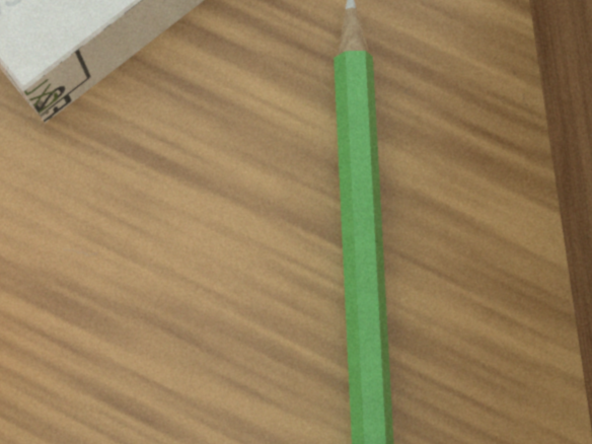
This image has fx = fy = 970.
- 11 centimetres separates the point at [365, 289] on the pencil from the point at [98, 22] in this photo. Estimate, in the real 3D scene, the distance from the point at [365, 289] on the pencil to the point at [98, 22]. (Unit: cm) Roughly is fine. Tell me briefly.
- 11 centimetres
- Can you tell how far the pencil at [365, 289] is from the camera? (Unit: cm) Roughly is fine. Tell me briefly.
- 29 centimetres.
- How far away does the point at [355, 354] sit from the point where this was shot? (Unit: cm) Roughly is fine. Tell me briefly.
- 29 centimetres.
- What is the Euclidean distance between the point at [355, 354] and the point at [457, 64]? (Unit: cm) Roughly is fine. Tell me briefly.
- 10 centimetres
